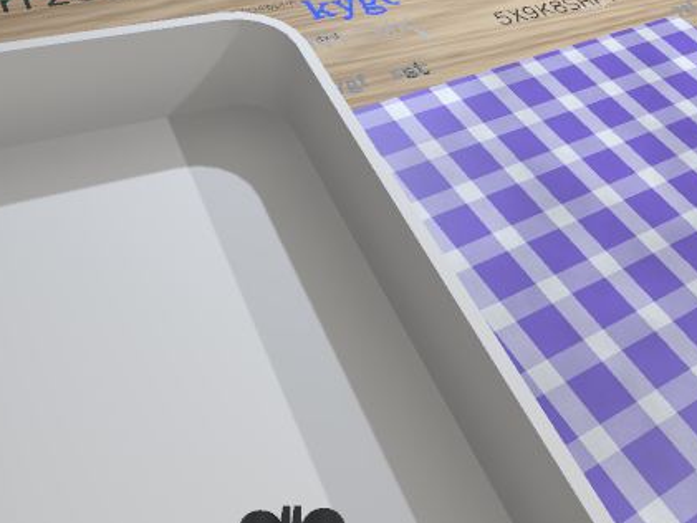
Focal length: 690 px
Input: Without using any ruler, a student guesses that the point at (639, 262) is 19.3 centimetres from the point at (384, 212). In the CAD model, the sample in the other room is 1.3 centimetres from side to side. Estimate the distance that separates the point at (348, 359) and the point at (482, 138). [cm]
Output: 16.3 centimetres
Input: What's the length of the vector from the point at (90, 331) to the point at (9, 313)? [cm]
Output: 3.3 centimetres
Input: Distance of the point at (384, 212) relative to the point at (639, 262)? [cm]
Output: 14.1 centimetres
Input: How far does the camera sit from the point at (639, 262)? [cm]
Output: 33.2 centimetres
